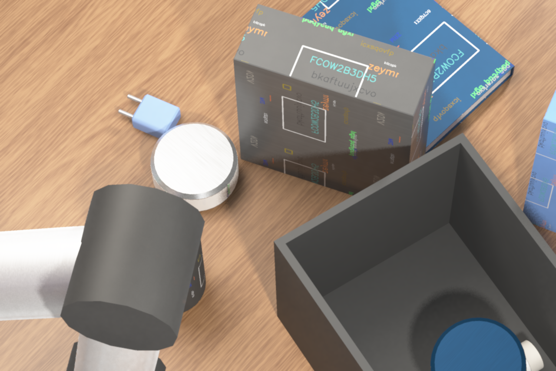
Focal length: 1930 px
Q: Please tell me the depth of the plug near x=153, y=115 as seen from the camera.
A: 1.91 metres
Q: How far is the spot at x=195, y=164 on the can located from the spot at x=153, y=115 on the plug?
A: 0.08 metres
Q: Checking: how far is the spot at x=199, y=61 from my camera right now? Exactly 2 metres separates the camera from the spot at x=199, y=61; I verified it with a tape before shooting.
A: 2 metres
